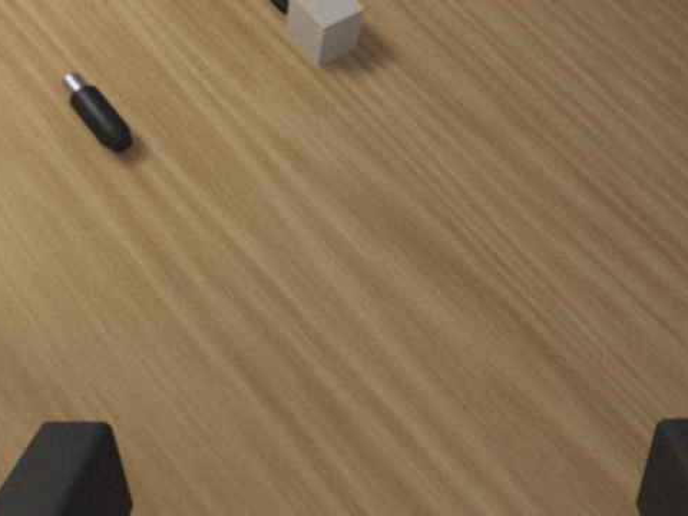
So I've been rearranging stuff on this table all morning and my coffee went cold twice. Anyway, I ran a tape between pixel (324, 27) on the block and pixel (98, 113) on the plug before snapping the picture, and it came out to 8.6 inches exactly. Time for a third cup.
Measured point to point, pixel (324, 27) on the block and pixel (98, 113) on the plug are 8.6 inches apart.
